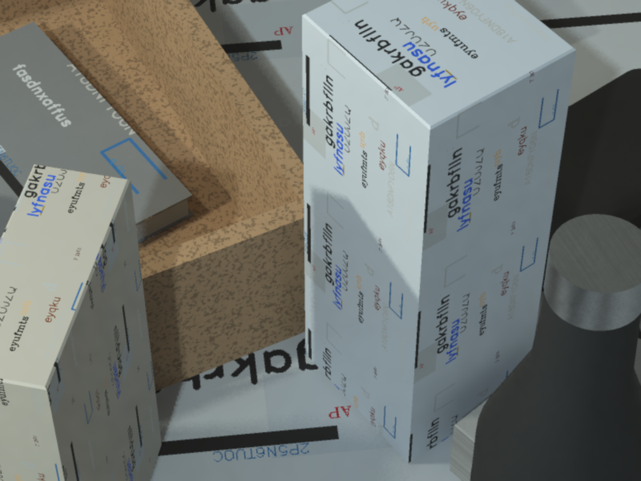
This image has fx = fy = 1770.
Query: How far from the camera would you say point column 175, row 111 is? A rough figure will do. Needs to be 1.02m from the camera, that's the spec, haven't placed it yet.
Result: Estimated at 0.87m.
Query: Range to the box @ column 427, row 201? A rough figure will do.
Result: I'd estimate 0.62m.
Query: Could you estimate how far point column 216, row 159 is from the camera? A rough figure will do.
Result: Estimated at 0.83m.
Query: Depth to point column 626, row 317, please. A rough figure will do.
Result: Somewhere near 0.51m.
